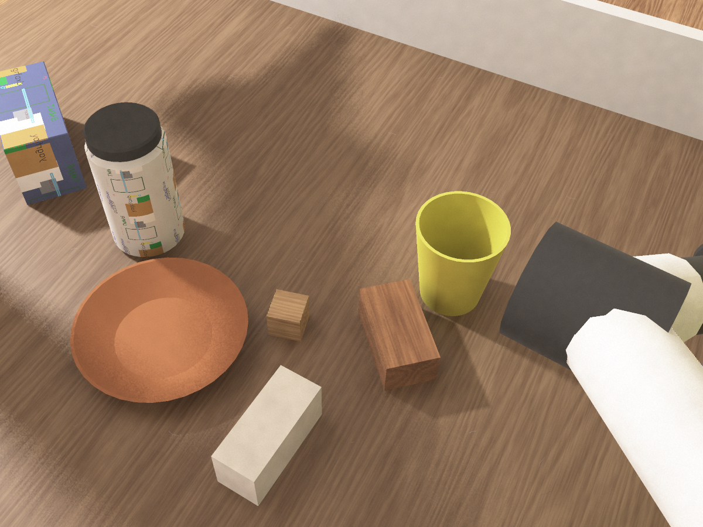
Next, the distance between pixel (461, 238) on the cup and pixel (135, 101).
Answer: Just about 447 mm.
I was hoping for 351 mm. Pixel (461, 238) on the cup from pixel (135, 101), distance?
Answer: Around 447 mm, point to point.
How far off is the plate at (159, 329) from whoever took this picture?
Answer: Its depth is about 741 mm.
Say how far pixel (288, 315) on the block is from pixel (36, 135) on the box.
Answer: My estimate is 322 mm.
